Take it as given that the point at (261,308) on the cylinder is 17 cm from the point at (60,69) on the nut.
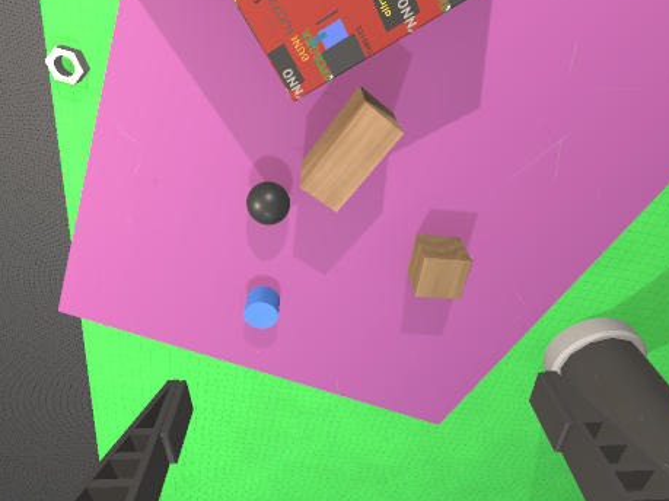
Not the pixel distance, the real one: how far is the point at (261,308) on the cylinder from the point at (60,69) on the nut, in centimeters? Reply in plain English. Straight line: 17 cm.
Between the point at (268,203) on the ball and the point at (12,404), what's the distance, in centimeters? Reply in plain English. It comes to 168 cm.
